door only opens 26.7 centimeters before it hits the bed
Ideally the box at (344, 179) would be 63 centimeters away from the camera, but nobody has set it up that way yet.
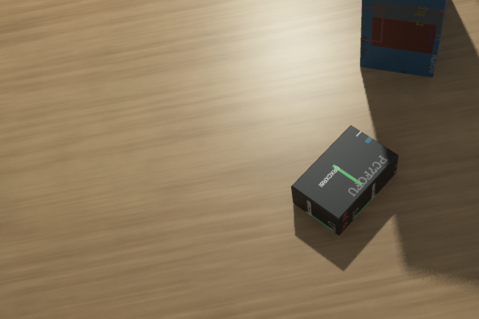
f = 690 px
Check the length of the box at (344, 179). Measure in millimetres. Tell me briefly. That's around 76 mm.
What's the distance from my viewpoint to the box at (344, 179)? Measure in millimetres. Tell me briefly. 517 mm or so.
